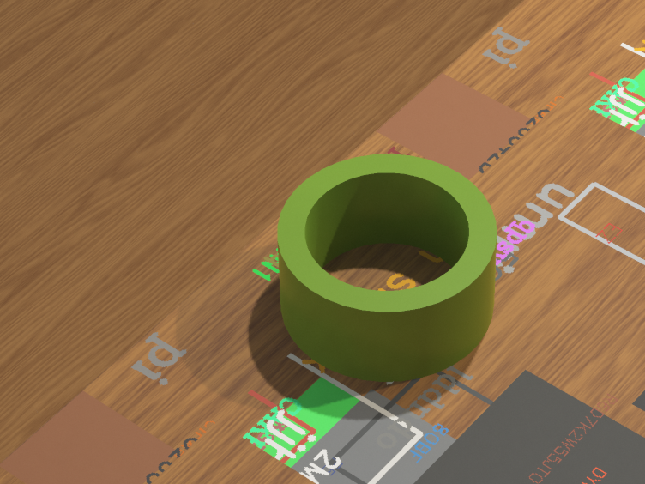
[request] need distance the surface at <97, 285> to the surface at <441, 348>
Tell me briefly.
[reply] Close to 127.2 cm.
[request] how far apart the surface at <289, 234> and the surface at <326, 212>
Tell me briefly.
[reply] 3.4 cm or so.
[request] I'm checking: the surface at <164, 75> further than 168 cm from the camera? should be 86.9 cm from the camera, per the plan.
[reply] yep
